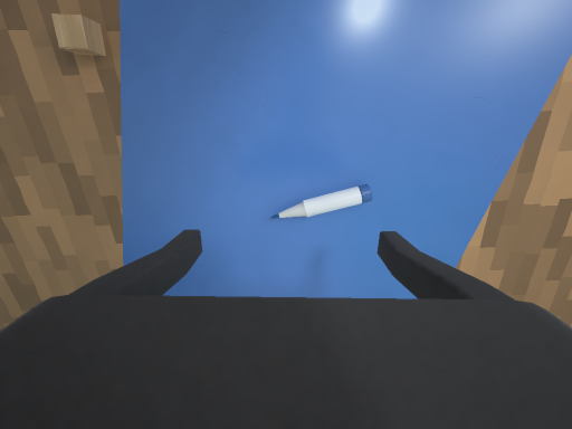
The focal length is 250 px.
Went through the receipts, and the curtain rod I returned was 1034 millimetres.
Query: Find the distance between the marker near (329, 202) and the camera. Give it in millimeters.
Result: Somewhere near 206 millimetres.
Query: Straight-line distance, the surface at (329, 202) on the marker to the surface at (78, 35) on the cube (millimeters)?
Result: approx 204 millimetres
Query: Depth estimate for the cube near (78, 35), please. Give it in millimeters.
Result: 164 millimetres from the camera.
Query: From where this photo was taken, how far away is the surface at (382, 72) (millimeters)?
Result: Somewhere near 185 millimetres.
